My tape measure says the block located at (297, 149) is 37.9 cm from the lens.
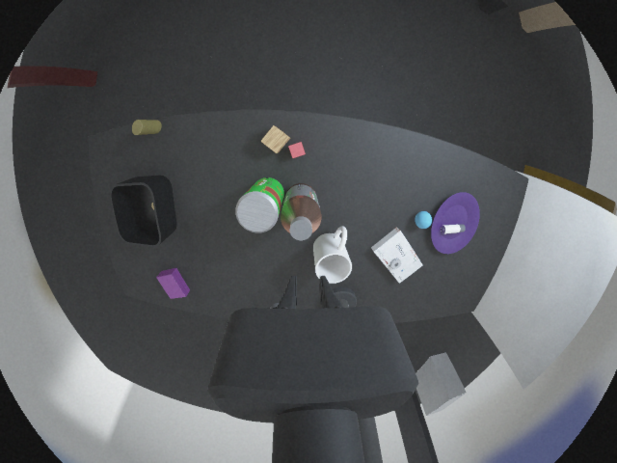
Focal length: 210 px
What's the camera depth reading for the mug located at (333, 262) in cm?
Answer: 49.5 cm
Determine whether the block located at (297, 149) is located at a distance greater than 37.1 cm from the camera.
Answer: yes
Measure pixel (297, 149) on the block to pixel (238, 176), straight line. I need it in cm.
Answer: 13.9 cm
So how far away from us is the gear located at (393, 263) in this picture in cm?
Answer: 48.8 cm
